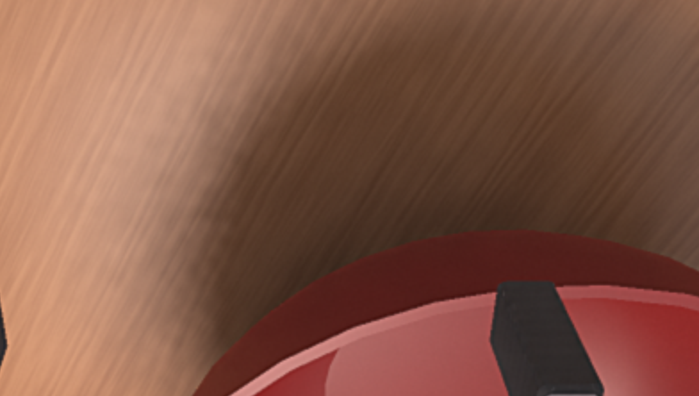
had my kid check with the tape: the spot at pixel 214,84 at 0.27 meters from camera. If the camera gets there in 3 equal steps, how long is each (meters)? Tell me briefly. Going by the figure you gave, it's 0.09 meters.
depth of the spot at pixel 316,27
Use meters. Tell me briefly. The camera is 0.26 meters from the spot at pixel 316,27.
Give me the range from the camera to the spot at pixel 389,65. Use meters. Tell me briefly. Depth: 0.27 meters.
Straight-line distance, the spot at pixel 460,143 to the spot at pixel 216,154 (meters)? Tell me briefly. Straight line: 0.08 meters.
